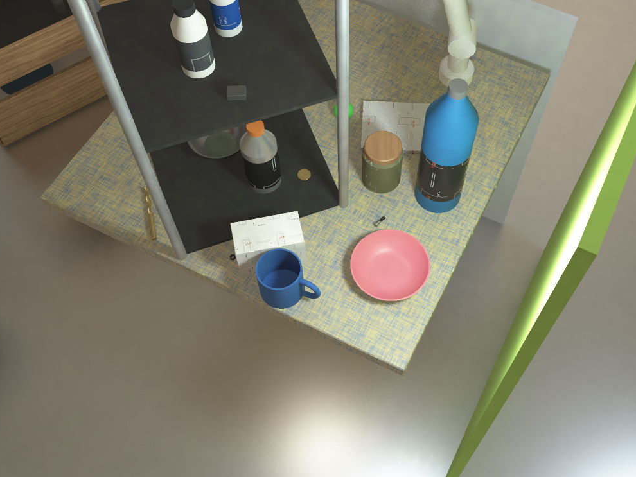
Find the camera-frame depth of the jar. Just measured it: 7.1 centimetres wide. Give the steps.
True size = 7.1 cm (from the question)
Opposite edges: (362, 161), (401, 163)
Size in pixels = sqrt((401 - 362)**2 + (163 - 161)**2) = 39 px
Focal length ~ 750 px
Distance = focal length * true size / size in pixels = 750 * 7.1 / 39 = 136.5 cm
